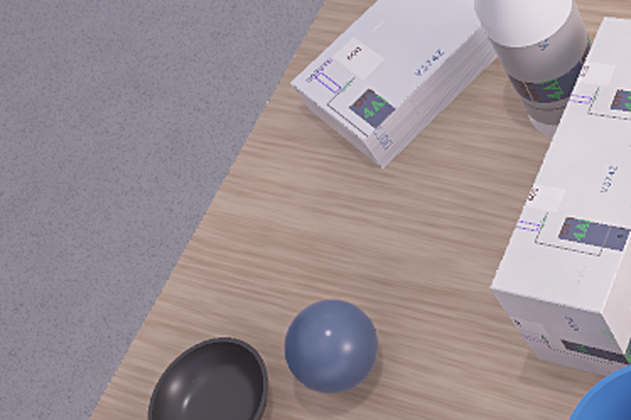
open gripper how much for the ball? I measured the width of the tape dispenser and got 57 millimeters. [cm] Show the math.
Depth: about 71.1 cm
Endpoints: (285, 346), (377, 346)
Size in the image = 377 - 285 = 92 px
Focal length: about 1200 px
Real size = depth * size in the image / focal length = 71.1 * 92 / 1200 = 5.5 cm
